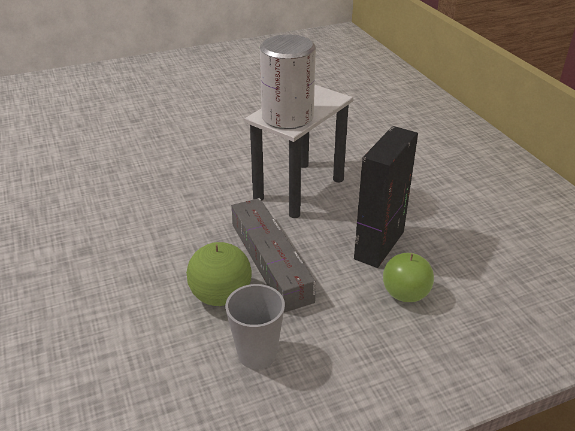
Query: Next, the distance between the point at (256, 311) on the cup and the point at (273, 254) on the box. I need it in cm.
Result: 11.1 centimetres
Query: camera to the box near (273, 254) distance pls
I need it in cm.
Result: 82.5 centimetres
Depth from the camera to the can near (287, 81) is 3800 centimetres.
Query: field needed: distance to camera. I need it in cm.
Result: 3800 centimetres can't be right. It looks like about 82.3 centimetres.
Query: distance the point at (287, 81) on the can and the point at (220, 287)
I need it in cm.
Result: 28.2 centimetres
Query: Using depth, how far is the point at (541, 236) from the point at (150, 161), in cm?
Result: 63.8 centimetres
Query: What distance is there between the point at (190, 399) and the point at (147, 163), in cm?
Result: 49.7 centimetres
